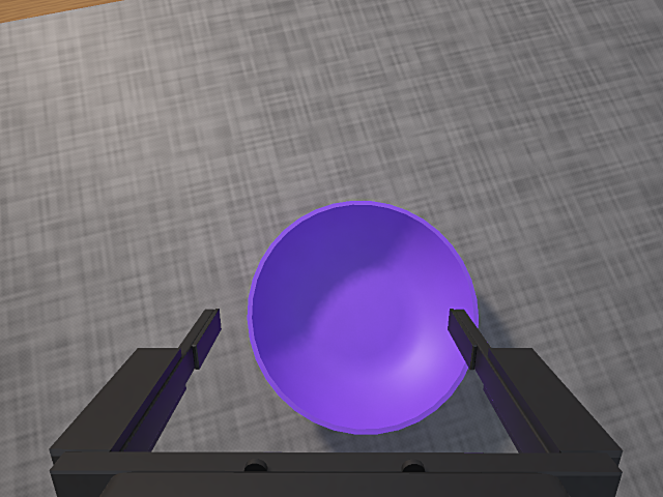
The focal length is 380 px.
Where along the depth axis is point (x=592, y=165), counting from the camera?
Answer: 13 in
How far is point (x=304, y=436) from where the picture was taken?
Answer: 10 in
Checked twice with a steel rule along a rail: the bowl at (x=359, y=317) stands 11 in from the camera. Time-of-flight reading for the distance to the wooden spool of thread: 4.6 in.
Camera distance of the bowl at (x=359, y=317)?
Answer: 11 in
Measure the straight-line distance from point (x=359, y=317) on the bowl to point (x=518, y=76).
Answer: 10 in
